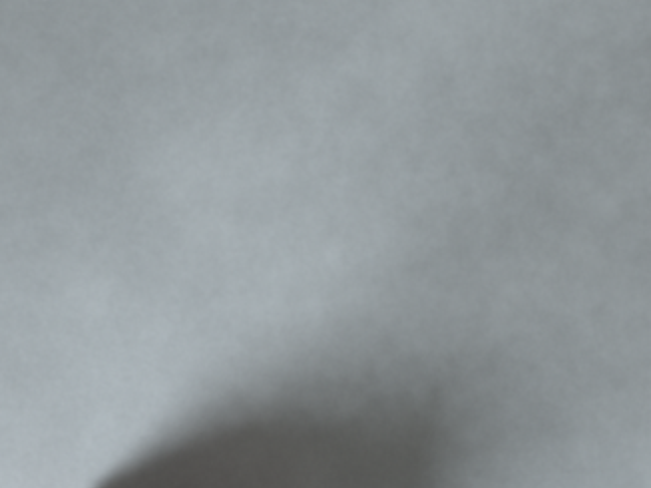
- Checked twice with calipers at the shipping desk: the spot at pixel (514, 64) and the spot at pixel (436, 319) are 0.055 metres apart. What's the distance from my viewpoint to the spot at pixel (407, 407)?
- 0.186 metres
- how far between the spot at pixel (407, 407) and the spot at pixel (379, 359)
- 0.013 metres
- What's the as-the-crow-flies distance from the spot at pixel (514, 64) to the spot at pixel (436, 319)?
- 0.055 metres
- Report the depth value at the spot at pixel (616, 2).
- 0.17 metres
